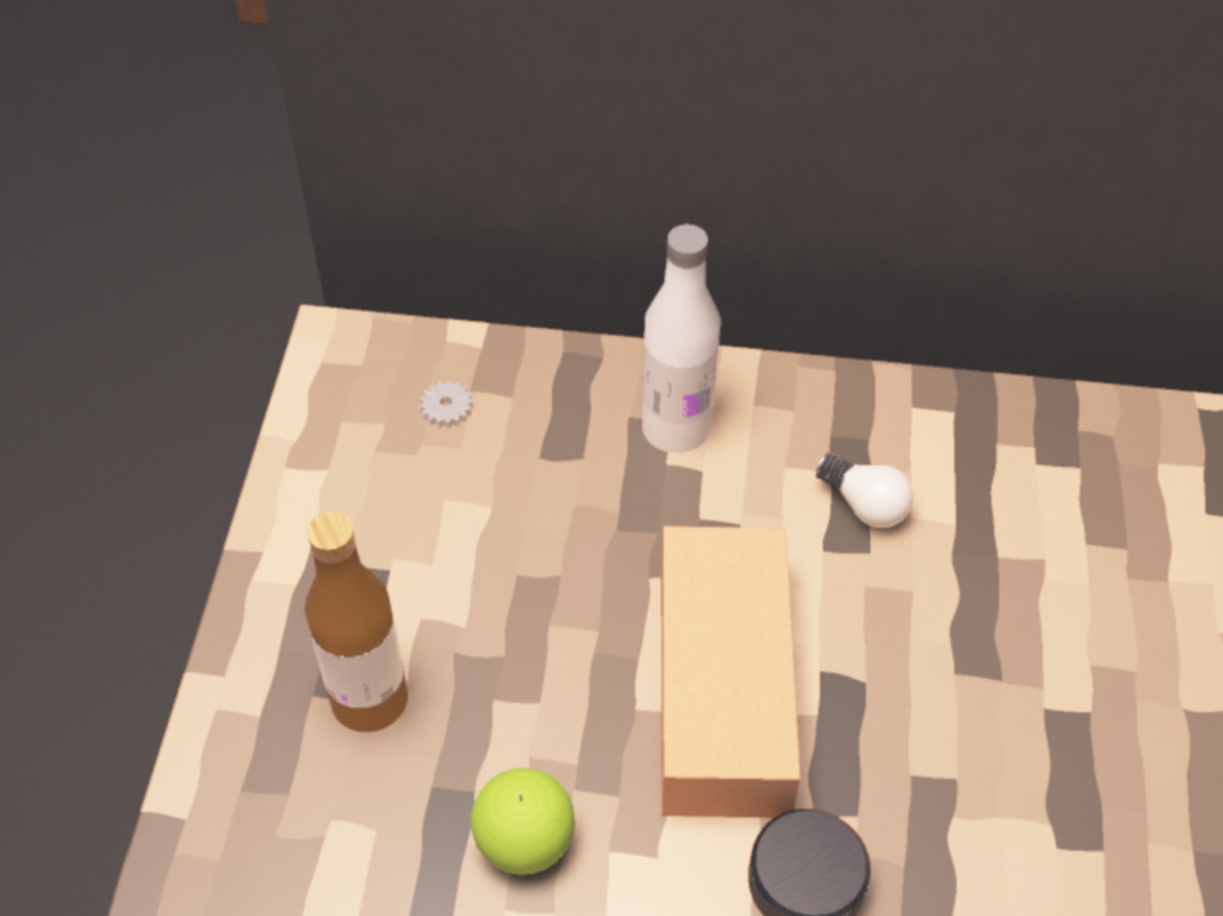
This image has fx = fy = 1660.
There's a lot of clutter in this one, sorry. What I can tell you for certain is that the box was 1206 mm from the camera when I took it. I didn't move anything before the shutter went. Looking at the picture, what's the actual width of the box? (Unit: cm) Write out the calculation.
Depth: about 120.6 cm (your figure)
Edges: (661, 671), (792, 671)
Span in pixels = 792 - 661 = 131 px
Actual span = depth * span in pixels / focal length = 120.6 * 131 / 1660 = 9.5 cm
